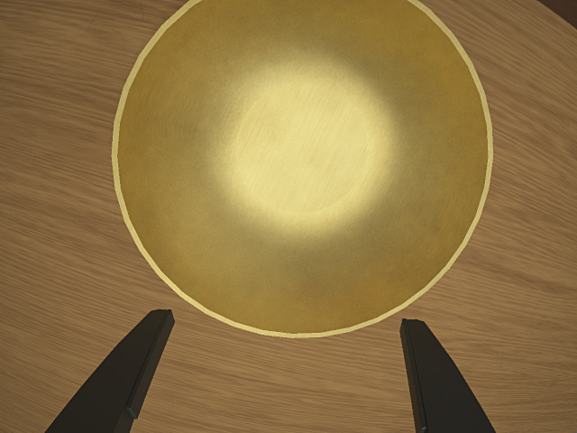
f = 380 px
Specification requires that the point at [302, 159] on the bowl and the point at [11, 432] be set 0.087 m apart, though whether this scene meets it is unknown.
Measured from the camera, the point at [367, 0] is 0.152 m away.
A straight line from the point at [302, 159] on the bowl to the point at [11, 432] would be 0.446 m long.
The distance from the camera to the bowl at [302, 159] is 0.216 m.
